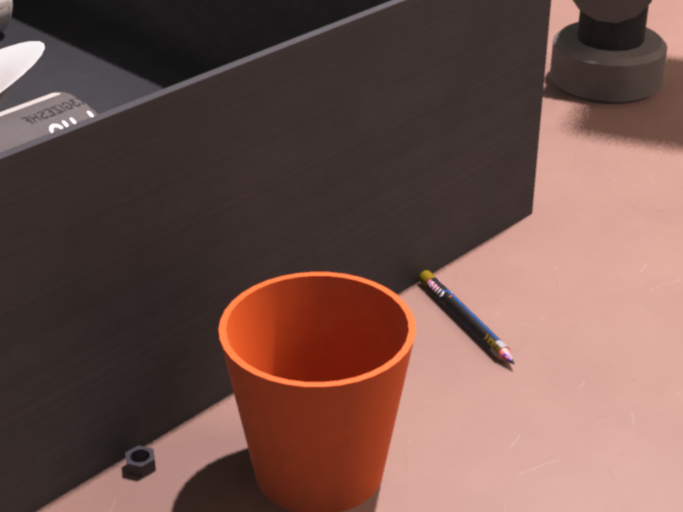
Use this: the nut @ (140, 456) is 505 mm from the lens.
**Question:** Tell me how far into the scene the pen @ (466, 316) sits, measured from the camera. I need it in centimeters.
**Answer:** 58

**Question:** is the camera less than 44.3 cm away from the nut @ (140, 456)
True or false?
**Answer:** False

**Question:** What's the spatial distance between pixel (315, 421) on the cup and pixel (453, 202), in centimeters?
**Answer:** 19.6

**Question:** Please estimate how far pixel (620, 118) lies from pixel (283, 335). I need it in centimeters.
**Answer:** 34.9

